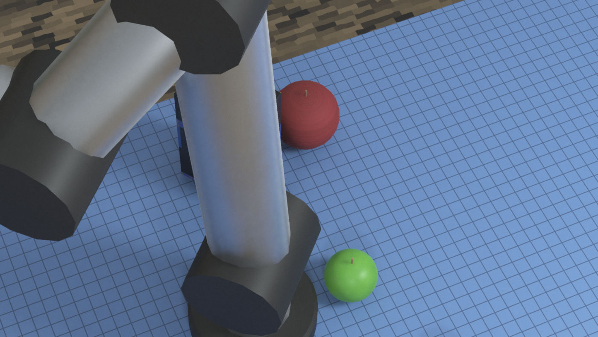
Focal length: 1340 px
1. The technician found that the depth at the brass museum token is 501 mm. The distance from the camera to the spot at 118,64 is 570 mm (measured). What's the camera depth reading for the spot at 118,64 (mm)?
570 mm
